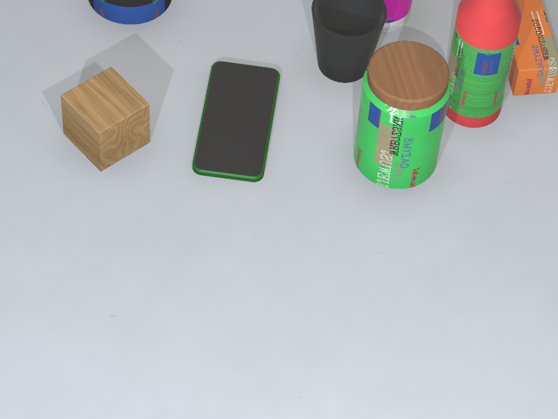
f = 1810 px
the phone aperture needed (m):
0.07
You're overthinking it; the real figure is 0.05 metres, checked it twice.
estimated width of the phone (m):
0.05
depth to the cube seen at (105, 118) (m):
1.22
